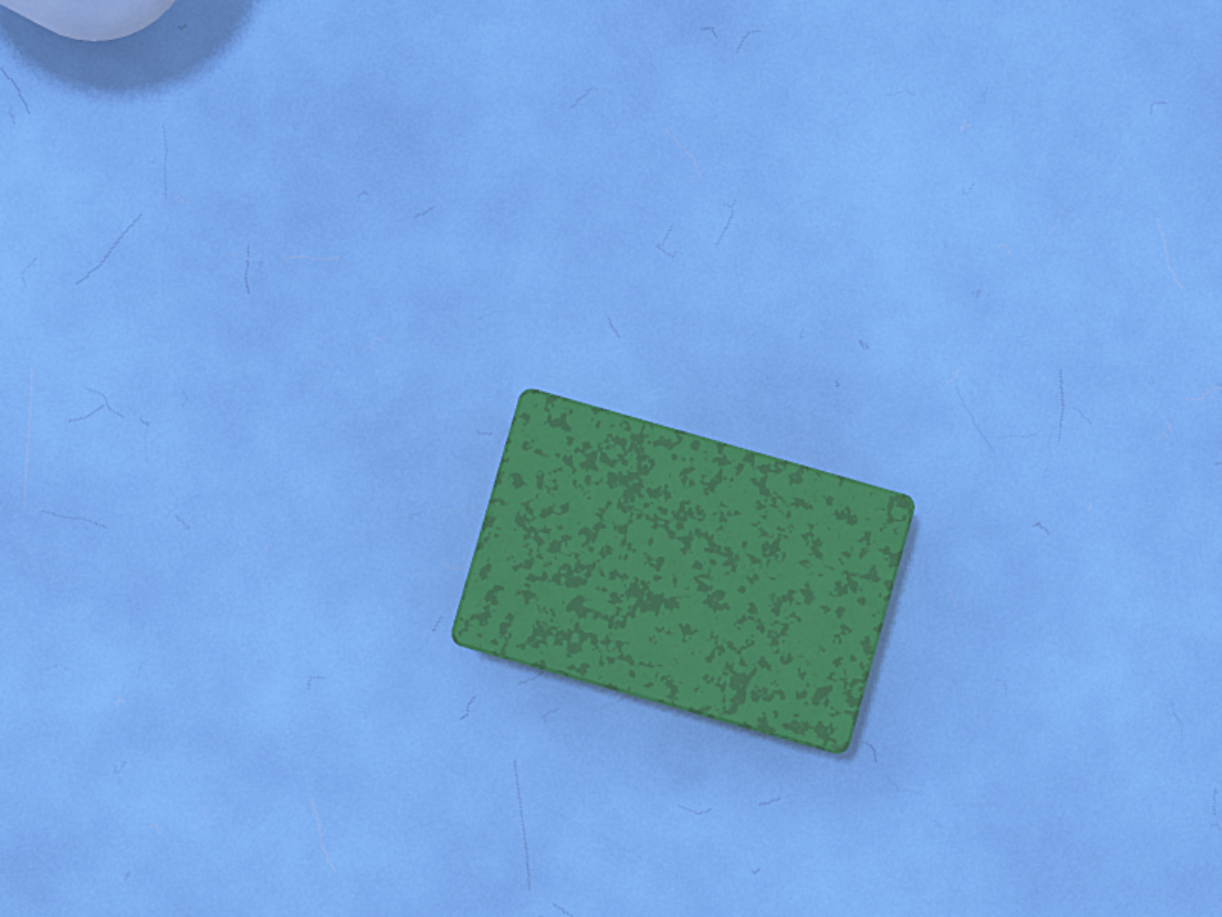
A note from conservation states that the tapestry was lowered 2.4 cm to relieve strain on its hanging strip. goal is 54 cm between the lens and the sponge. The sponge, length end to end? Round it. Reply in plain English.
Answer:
My estimate is 10 cm.
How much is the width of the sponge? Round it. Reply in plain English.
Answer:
Probably around 7 cm.
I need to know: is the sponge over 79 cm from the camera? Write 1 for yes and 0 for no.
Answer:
0
